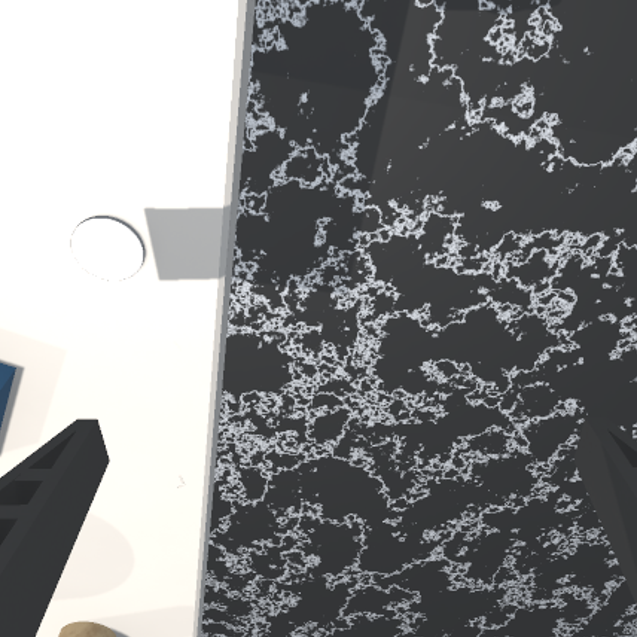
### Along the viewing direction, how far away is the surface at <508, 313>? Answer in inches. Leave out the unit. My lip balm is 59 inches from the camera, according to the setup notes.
50.6

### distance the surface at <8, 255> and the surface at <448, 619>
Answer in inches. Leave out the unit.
87.6

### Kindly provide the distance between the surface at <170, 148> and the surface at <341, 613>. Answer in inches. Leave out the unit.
84.2

